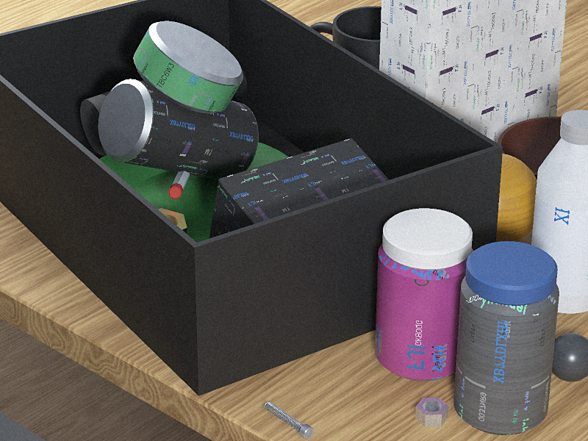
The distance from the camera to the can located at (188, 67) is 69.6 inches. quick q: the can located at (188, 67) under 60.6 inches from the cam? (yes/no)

no

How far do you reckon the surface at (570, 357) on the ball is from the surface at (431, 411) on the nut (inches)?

5.6 inches

